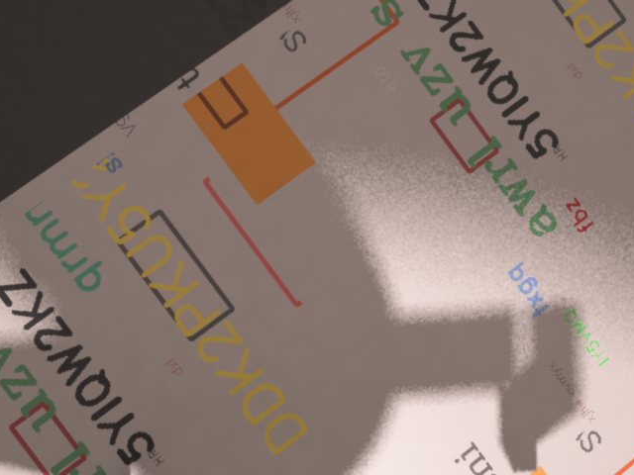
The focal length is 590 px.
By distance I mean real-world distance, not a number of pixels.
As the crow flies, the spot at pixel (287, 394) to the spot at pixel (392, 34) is 0.104 meters.
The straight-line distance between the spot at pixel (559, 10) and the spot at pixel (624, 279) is 0.08 meters.
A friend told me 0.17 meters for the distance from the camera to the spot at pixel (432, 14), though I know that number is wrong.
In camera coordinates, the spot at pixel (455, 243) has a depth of 0.163 meters.
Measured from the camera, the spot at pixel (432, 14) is 0.166 meters away.
